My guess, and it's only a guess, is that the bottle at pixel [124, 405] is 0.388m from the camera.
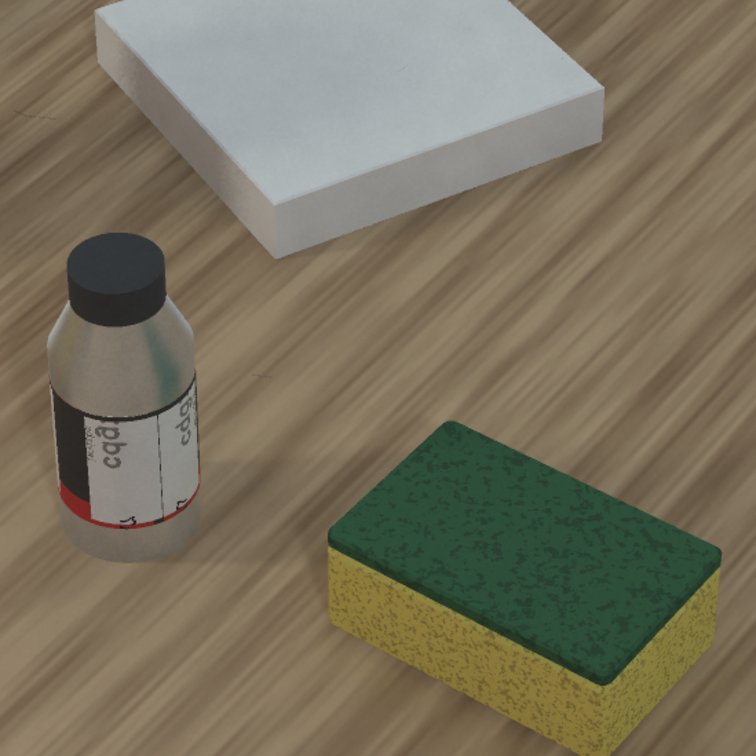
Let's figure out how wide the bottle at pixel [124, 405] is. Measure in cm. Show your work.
Depth ≈ 101.1 cm
Endpoints: (52, 402), (196, 392)
Size in the image = √((196 - 52)² + (402 - 392)²) = 144 px
Focal length ≈ 3260 px
True size = depth · size in the image / focal length = 101.1 · 144 / 3260 = 4.5 cm
